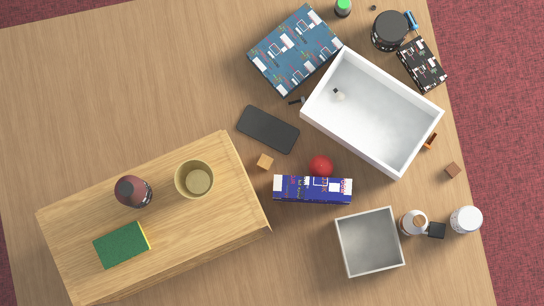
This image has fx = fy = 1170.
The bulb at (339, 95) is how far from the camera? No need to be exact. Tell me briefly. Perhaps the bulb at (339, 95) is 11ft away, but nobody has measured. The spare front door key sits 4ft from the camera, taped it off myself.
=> Roughly 10ft.
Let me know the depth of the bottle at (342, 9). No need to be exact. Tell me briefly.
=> Estimated at 10ft.
